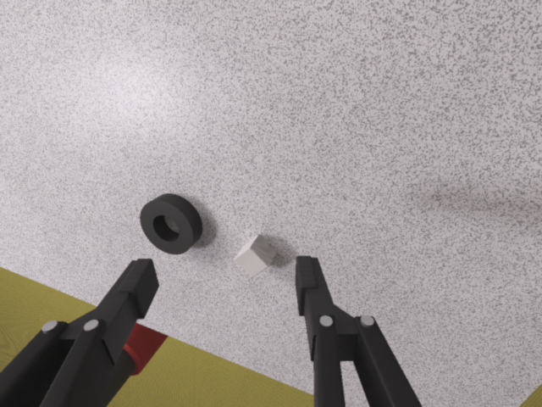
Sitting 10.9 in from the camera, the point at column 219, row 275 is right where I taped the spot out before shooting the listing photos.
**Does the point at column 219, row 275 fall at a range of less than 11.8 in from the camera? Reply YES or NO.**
YES

